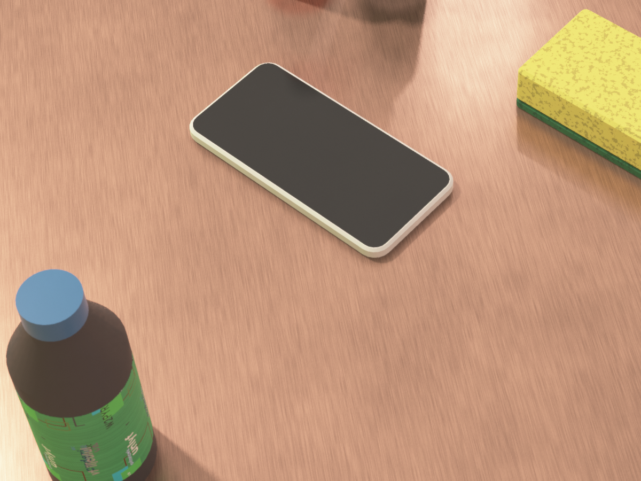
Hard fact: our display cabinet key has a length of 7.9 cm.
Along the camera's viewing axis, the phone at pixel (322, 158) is 89.2 cm out.
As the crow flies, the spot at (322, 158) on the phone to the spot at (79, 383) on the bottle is 25 cm.
